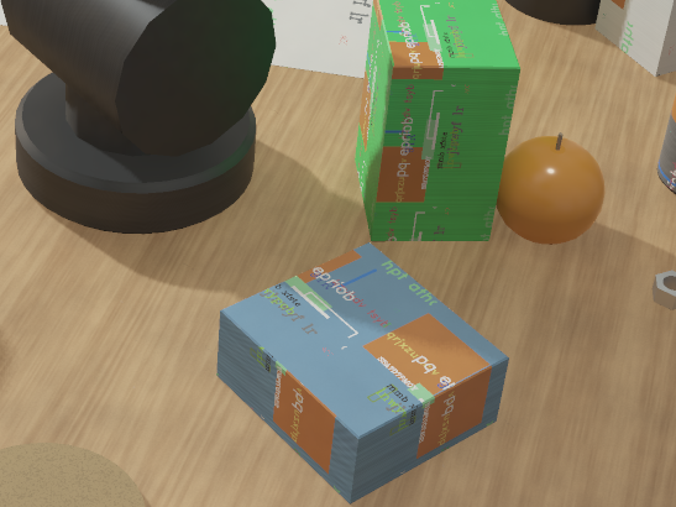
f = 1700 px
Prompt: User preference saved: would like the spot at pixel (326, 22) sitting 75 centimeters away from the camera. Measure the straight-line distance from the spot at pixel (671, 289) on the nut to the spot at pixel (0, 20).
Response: 46 centimeters

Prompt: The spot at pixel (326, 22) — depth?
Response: 111 centimeters

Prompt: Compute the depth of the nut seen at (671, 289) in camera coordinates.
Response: 91 centimeters

